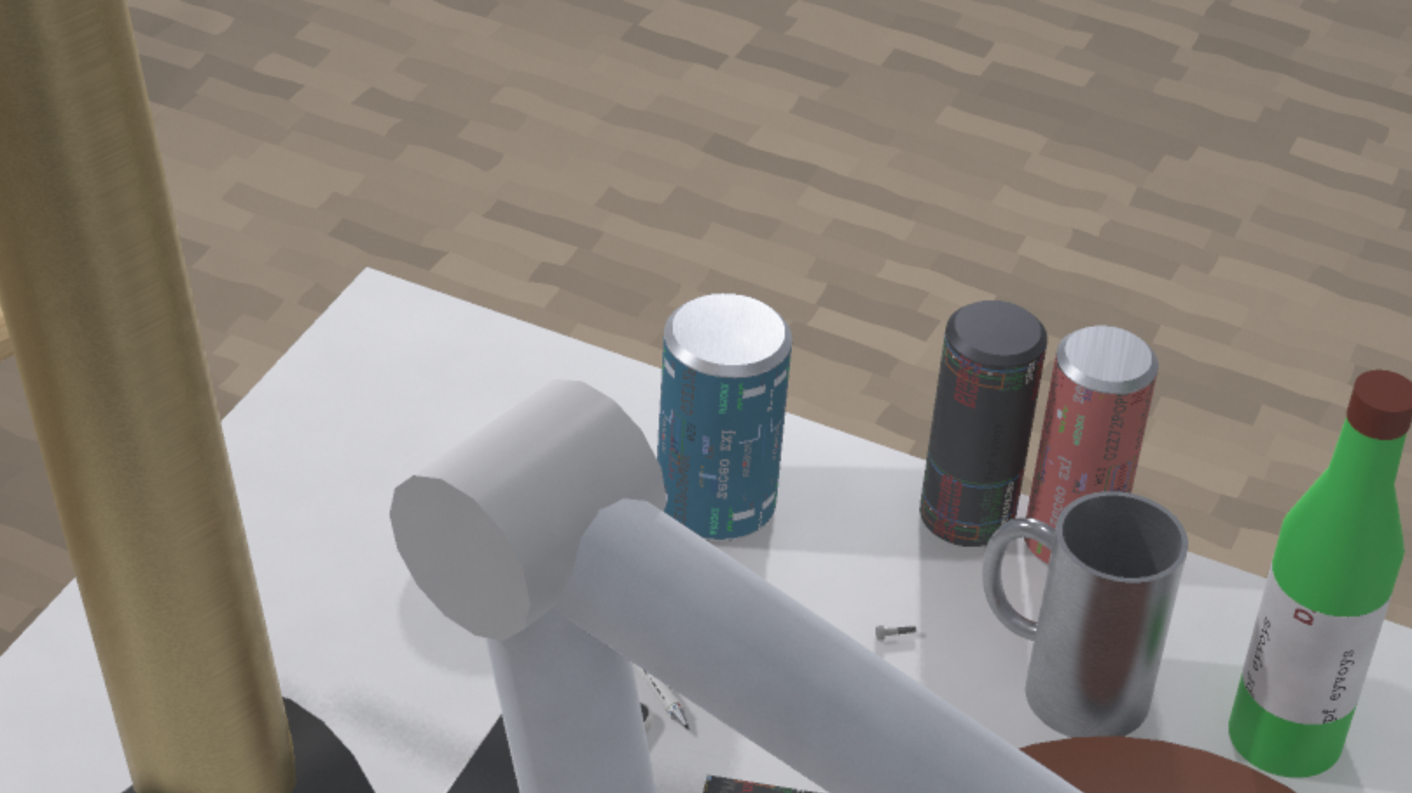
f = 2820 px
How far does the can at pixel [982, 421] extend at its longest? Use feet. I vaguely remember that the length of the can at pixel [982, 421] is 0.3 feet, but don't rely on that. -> approx. 0.5 feet
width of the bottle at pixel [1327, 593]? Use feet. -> approx. 0.2 feet
